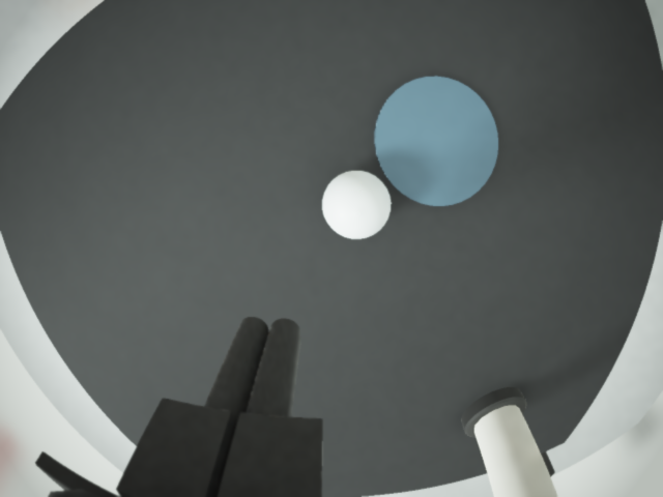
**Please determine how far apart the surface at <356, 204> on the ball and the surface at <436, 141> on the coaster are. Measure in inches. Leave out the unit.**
3

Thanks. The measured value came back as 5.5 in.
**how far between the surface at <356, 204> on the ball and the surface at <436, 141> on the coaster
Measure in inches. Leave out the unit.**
5.5

